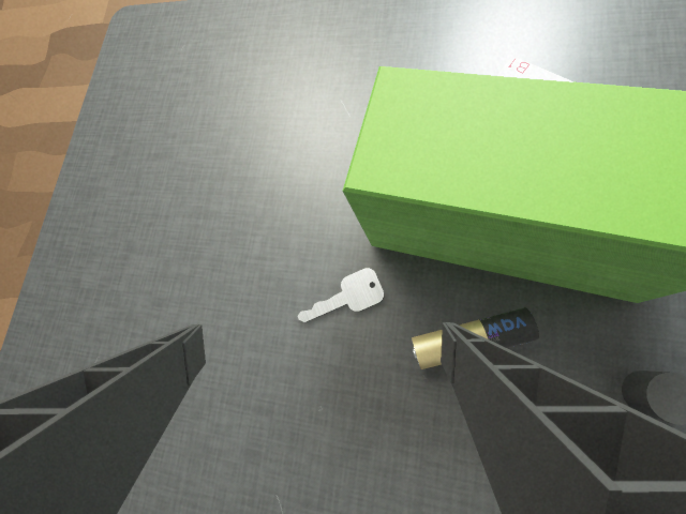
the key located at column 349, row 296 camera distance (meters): 0.239
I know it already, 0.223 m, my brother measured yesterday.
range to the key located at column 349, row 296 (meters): 0.223
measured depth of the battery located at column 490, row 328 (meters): 0.189
